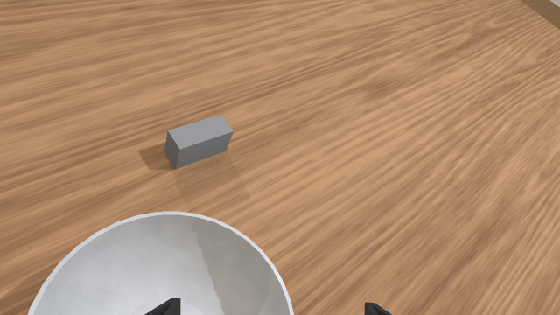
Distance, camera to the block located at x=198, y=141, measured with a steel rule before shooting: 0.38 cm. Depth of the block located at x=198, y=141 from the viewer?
I think there's been a mix-up: it looks like 0.38m, not 0.38 cm.

